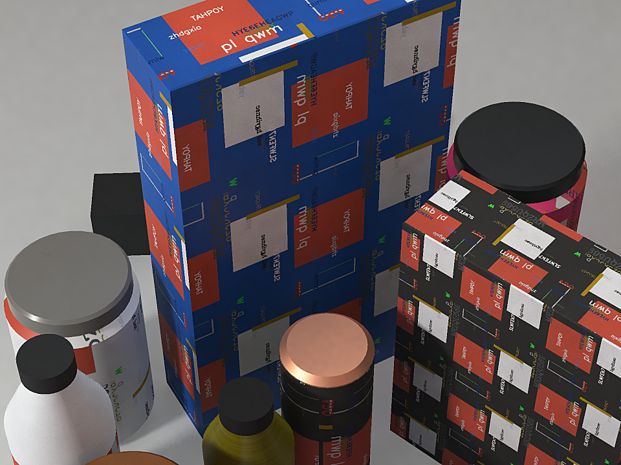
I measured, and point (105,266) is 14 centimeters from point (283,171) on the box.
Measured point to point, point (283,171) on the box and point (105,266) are 14 centimeters apart.
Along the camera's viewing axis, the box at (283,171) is 80.1 centimeters out.
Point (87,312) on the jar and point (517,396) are 25.6 centimeters apart.
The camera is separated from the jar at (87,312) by 84.4 centimeters.
